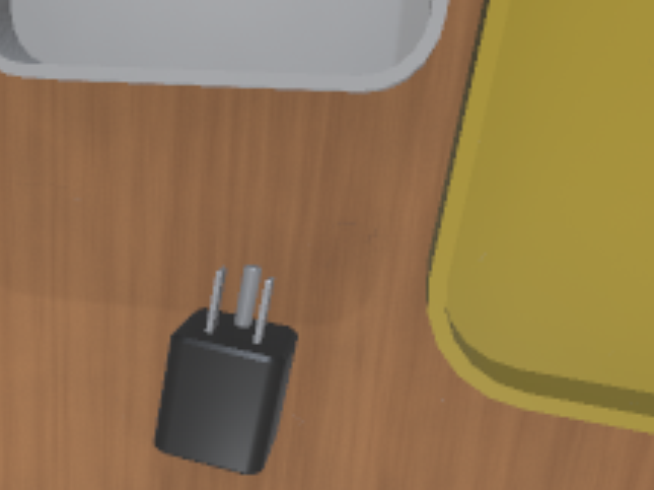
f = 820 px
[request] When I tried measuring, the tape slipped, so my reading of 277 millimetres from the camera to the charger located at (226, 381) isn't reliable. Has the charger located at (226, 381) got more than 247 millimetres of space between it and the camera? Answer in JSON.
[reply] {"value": false}
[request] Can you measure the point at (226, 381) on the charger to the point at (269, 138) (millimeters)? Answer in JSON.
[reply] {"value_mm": 67}
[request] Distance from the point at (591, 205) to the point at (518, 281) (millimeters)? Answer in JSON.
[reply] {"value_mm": 24}
